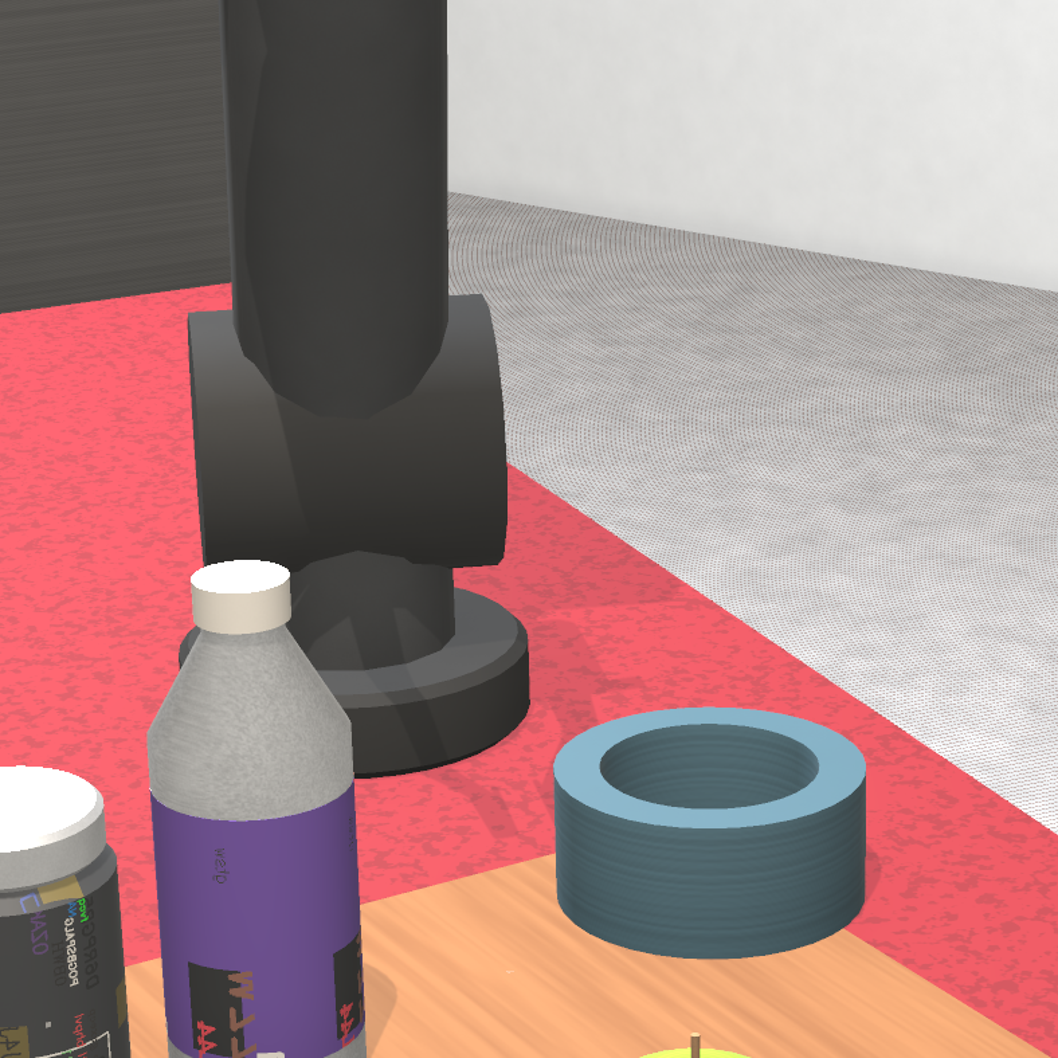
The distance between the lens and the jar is 35.6 inches.
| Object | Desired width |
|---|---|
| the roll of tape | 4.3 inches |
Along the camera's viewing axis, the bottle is 39.1 inches out.
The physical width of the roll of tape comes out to 4.2 inches.
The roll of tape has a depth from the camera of 43.2 inches.
